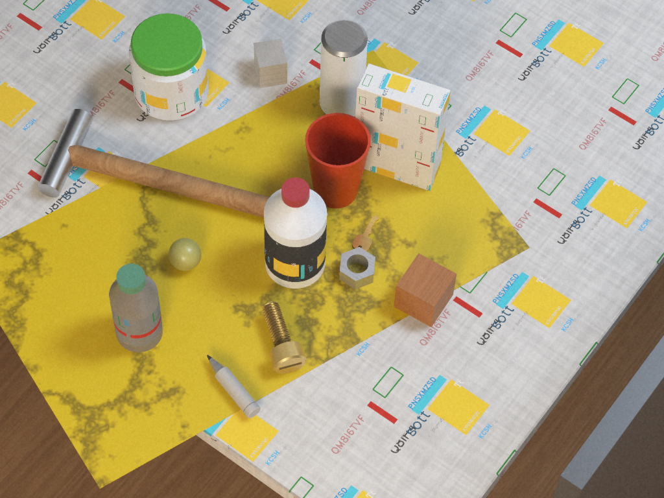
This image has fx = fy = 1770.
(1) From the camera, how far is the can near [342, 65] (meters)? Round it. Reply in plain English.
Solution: The z-distance from the camera to the can near [342, 65] is 2 m.
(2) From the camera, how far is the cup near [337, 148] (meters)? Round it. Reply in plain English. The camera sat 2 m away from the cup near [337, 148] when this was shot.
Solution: The cup near [337, 148] is at a depth of 2 m.
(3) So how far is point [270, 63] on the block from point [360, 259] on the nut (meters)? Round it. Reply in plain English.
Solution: Taking depth into account, point [270, 63] on the block and point [360, 259] on the nut are 0.3 m apart.
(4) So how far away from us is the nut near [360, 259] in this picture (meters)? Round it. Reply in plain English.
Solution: The distance from the camera to the nut near [360, 259] is 2 m.
